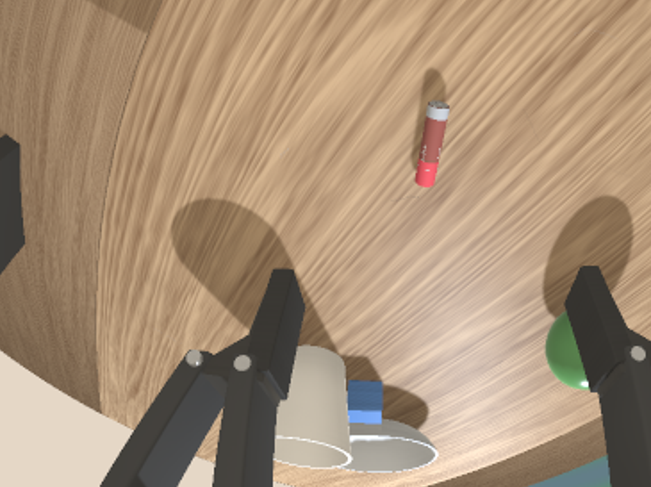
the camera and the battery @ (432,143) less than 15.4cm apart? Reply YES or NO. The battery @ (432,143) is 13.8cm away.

YES

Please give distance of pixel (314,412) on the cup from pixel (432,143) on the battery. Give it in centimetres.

16.3

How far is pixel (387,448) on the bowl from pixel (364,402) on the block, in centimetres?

14.1

